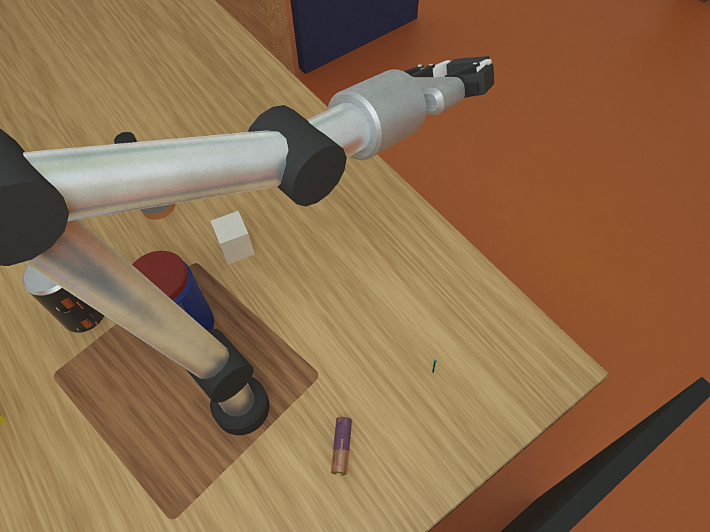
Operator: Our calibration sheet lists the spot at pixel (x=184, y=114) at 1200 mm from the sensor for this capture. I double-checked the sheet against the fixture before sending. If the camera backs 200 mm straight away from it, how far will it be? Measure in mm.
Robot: 1400 mm.
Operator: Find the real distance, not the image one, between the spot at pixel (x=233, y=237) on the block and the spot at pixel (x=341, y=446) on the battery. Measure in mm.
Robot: 384 mm.
